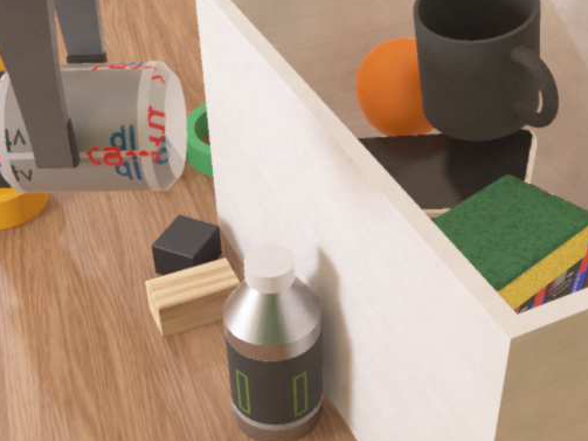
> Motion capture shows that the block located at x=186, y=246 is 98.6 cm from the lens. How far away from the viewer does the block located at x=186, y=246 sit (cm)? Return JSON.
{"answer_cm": 98.6}
